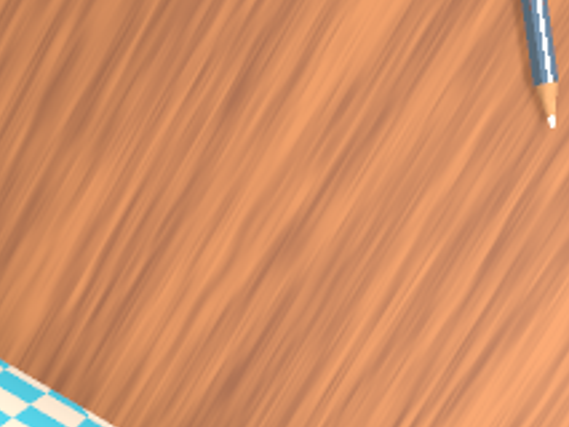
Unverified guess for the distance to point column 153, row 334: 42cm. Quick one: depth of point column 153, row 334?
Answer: I'd say 31.4cm.
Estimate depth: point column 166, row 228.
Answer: Maybe 31.3cm.
